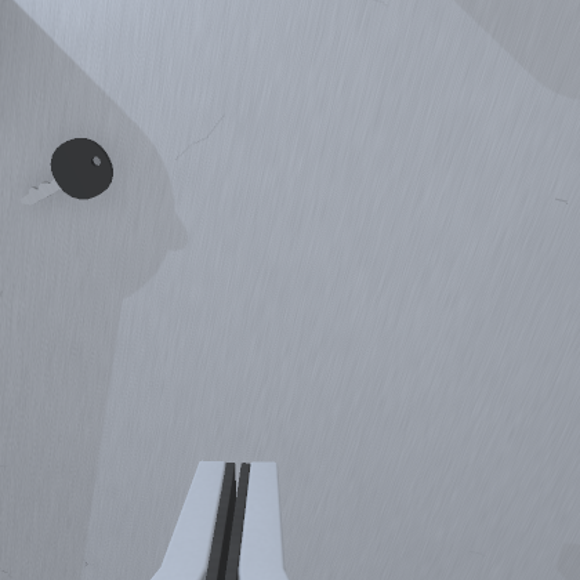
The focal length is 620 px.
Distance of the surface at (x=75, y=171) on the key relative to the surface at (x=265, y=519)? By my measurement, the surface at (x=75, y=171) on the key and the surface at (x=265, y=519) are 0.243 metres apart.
Straight line: 0.243 metres.
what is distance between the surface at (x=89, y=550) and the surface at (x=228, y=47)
0.315 metres
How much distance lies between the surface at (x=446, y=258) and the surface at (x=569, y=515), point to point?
It comes to 0.187 metres.
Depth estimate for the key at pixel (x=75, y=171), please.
0.314 metres from the camera.
